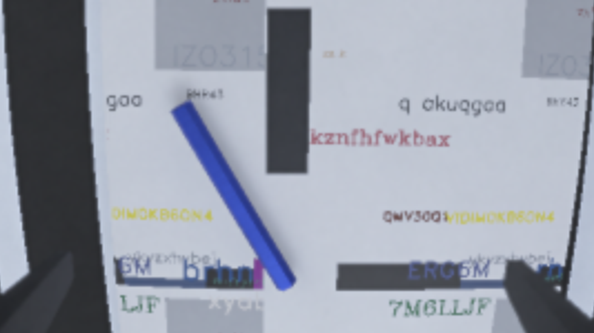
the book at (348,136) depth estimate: 187 mm
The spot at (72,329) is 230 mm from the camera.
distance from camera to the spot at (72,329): 230 mm
